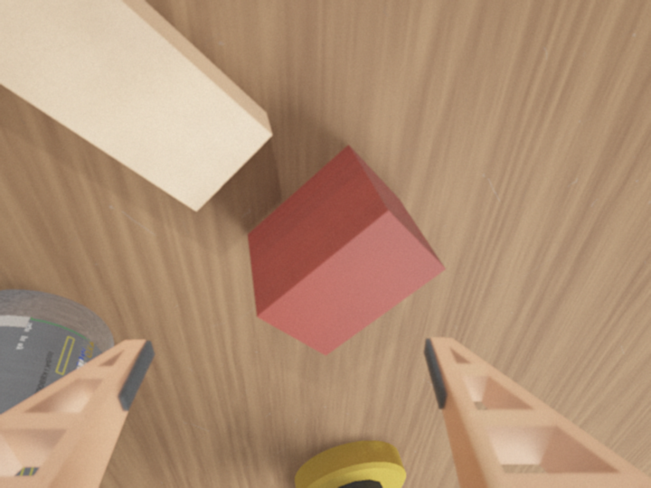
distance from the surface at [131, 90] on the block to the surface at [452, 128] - 12.1 cm
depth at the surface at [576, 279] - 25.6 cm
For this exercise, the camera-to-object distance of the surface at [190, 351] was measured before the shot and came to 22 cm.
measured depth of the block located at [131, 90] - 11.8 cm
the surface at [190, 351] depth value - 22 cm
